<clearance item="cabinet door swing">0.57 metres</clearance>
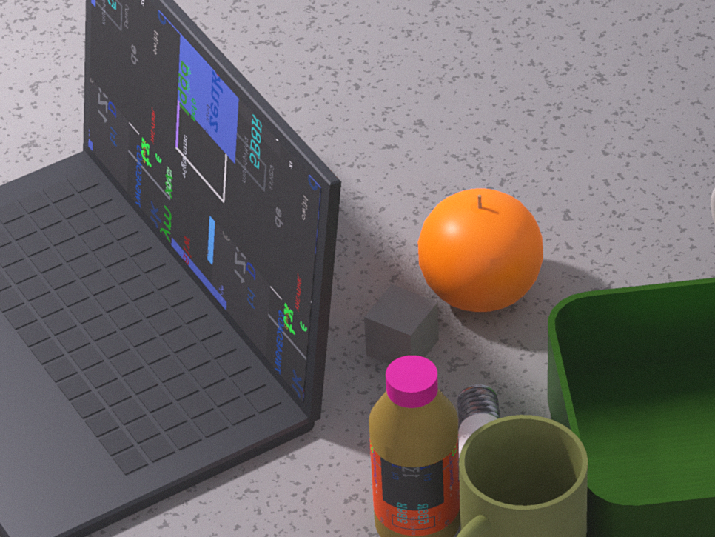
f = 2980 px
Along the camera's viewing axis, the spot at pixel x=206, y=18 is 2.17 metres out.
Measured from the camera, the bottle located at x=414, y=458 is 1.74 metres away.
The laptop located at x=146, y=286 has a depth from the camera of 1.95 metres.
